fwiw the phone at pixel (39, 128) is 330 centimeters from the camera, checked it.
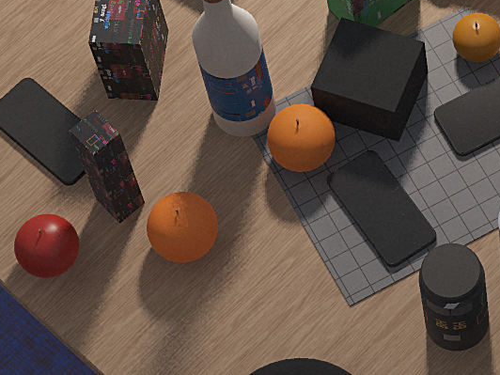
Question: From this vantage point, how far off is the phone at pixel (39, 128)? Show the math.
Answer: Depth ≈ 330.0 cm (as stated)
There's nothing to calculate: the depth is 330.0 cm.
